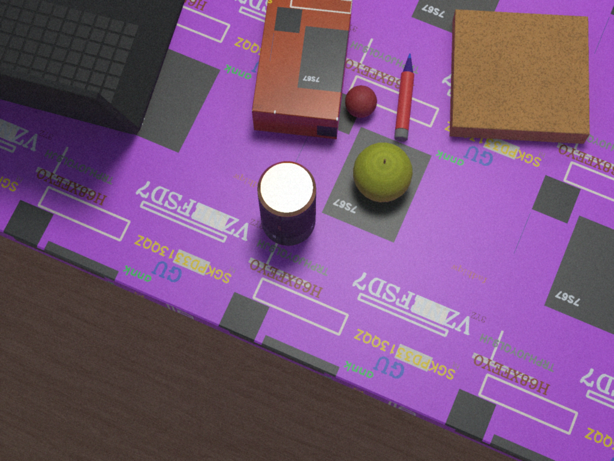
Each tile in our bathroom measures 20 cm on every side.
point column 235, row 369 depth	233 cm
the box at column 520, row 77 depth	145 cm
